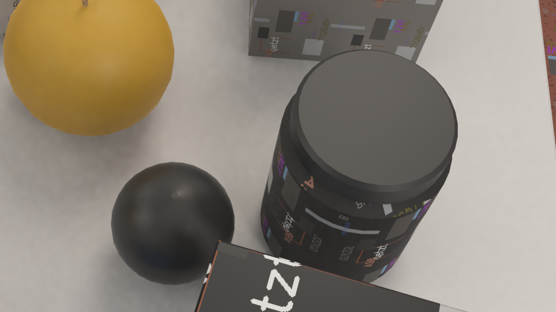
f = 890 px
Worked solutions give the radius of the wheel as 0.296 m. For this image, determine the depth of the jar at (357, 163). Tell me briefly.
The camera is separated from the jar at (357, 163) by 0.351 m.
